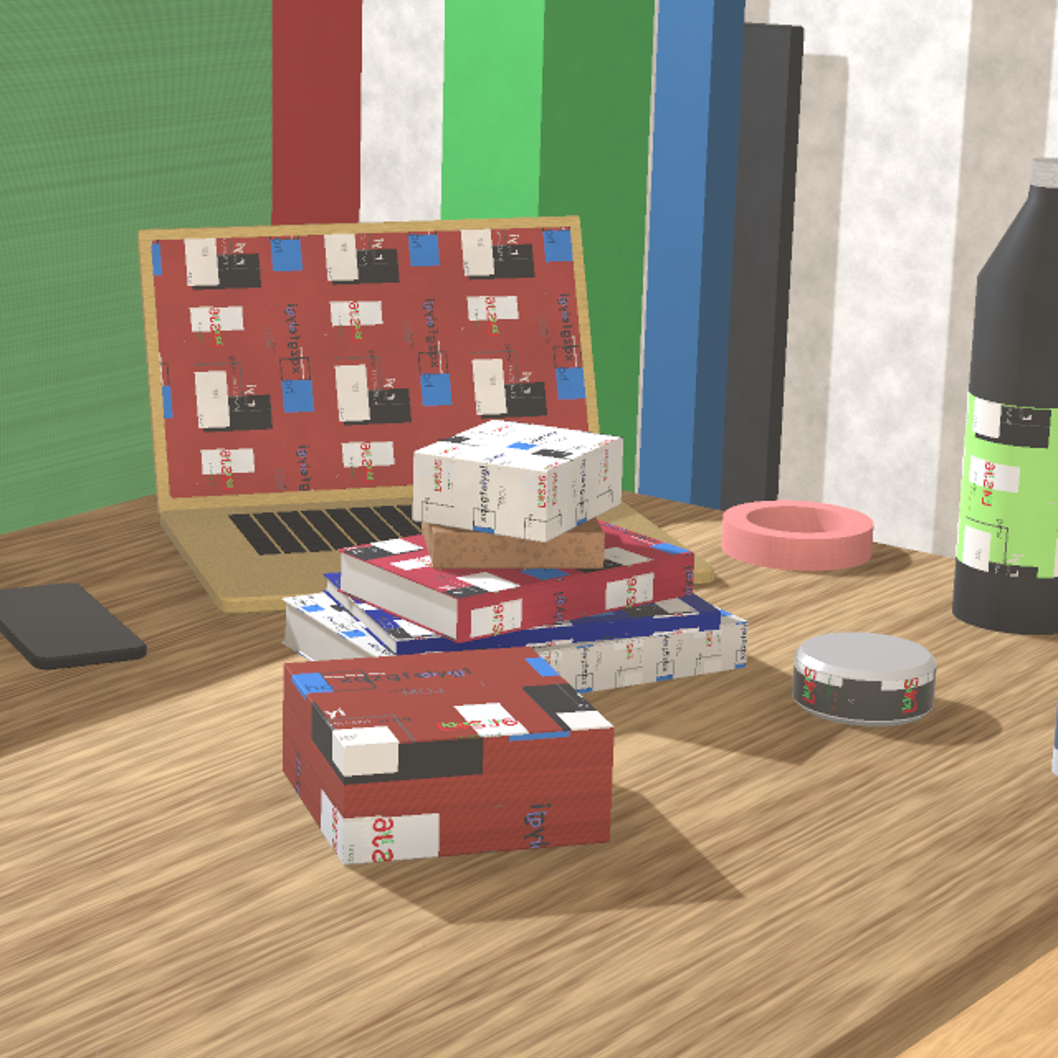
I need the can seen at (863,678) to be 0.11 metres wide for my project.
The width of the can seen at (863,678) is 0.08 metres.
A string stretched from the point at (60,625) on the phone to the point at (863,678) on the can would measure 0.52 metres.
